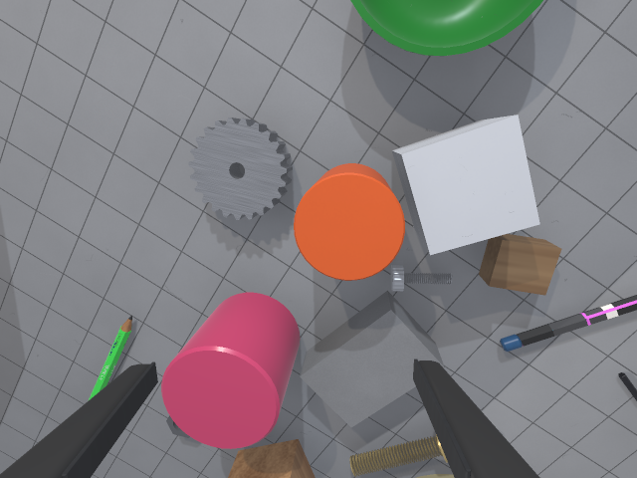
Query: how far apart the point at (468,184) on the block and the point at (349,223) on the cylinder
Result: 0.049 m
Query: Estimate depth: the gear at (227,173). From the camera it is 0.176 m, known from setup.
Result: 0.176 m
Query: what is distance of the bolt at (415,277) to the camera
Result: 0.187 m
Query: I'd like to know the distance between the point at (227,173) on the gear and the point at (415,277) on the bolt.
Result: 0.112 m
